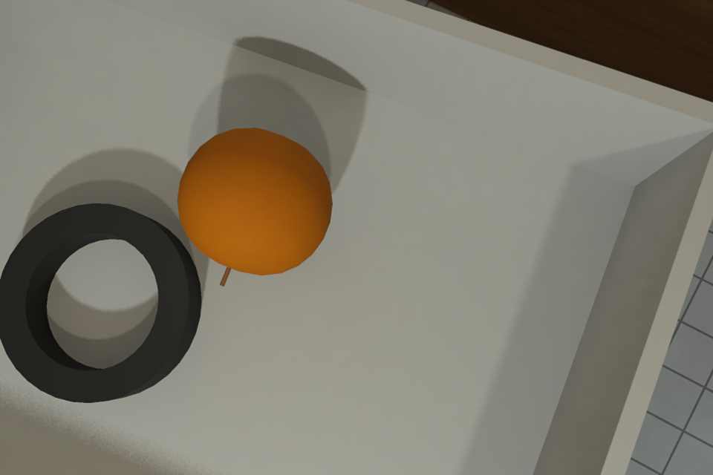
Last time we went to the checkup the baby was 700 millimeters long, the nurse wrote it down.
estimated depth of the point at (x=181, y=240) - 429 millimeters.
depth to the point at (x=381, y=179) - 425 millimeters.
